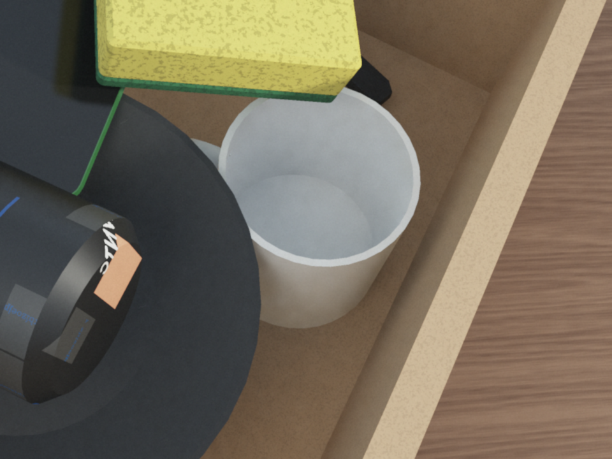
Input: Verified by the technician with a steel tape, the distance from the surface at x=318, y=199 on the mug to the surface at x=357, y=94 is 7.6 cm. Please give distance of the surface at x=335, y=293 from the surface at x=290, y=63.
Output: Straight line: 9.7 cm.
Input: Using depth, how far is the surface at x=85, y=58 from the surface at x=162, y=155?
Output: 4.2 cm
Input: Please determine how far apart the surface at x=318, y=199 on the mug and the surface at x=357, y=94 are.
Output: You said it's 7.6 cm.
